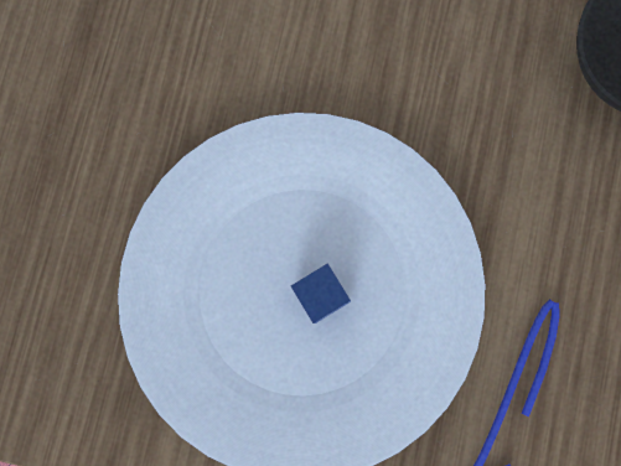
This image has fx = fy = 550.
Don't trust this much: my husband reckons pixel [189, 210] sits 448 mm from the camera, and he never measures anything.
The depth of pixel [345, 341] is 401 mm.
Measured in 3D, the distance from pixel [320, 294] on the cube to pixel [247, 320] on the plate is 66 mm.
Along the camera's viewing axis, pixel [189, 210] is 418 mm out.
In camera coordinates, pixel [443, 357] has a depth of 385 mm.
